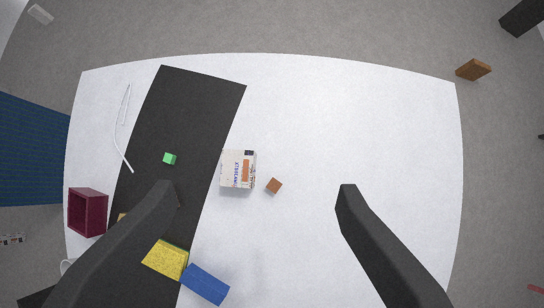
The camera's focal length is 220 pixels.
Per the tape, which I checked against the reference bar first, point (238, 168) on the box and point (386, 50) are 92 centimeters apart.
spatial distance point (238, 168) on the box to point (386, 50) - 92 centimeters
